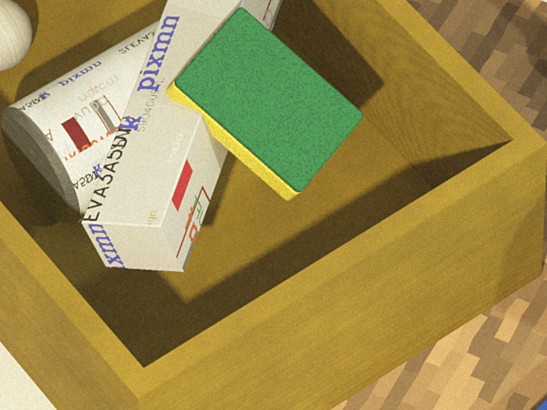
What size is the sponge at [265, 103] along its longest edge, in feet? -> about 0.3 ft
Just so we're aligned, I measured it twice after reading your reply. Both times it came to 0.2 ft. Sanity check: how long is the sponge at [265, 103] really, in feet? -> 0.2 ft
